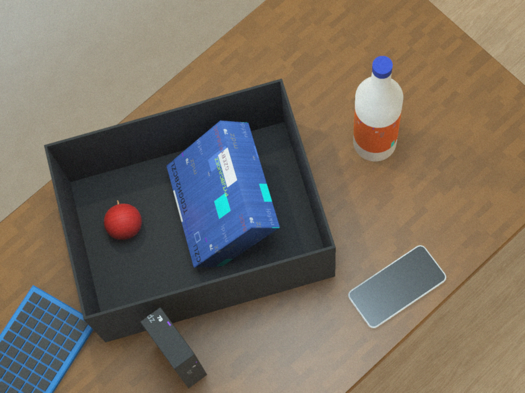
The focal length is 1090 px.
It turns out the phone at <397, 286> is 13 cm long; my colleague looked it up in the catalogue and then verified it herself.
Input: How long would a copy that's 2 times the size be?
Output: 26 cm
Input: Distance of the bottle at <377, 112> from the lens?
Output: 143 cm
